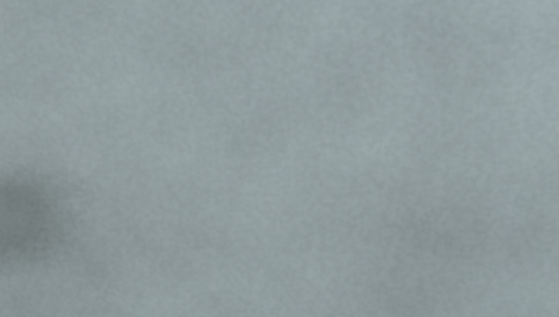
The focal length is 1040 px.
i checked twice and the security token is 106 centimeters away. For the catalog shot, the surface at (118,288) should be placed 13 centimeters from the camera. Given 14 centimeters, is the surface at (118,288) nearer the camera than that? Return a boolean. false
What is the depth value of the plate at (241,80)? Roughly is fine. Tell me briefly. 15 centimeters, roughly.
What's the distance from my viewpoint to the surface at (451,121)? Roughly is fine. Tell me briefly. Looks like 14 centimeters.
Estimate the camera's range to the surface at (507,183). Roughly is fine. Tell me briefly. Approximately 15 centimeters.
